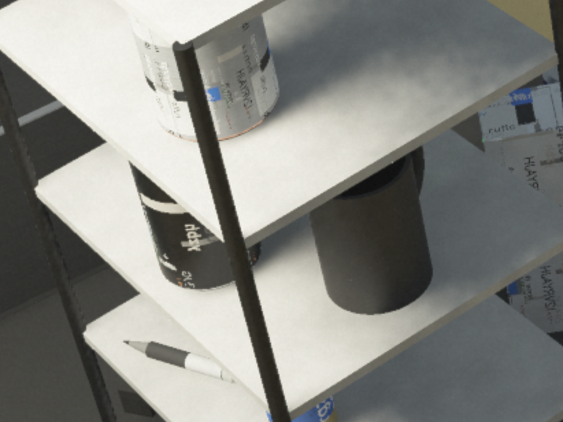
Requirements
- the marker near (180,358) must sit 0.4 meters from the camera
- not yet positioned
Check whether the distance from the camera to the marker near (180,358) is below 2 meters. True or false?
True.
